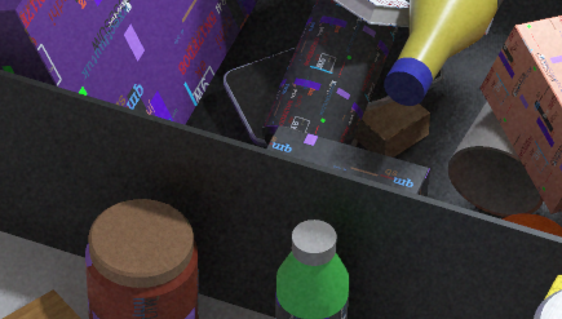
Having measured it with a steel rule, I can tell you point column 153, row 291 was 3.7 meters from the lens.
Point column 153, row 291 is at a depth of 3.7 meters.
